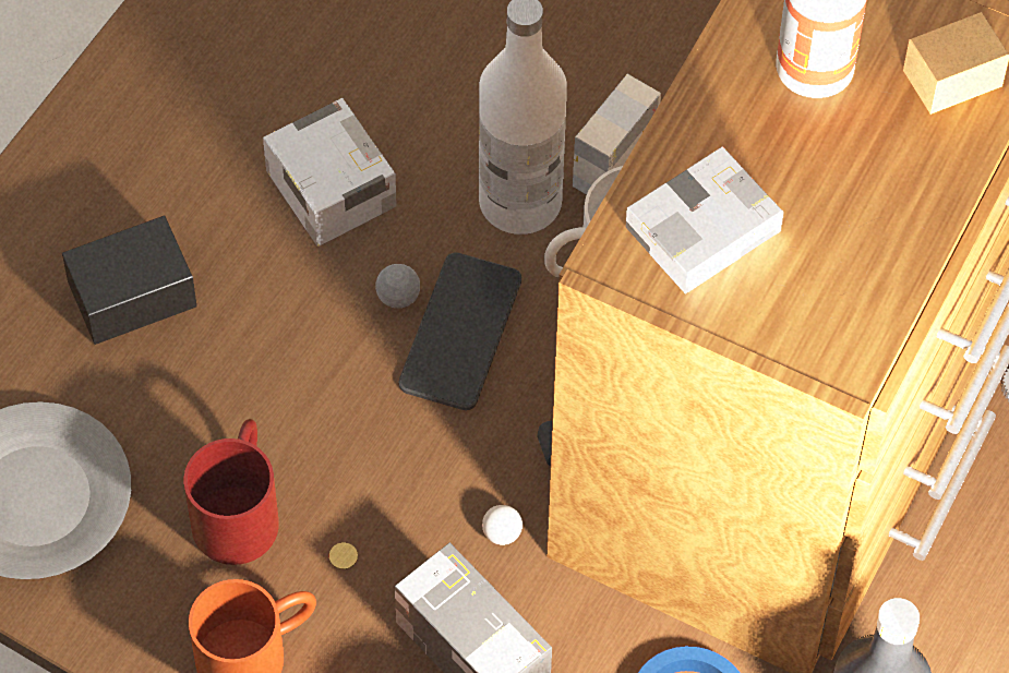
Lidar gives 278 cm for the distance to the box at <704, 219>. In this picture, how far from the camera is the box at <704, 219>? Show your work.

Distance = 278.0 cm (as stated)
No estimate is needed, so the answer is 278.0 cm.
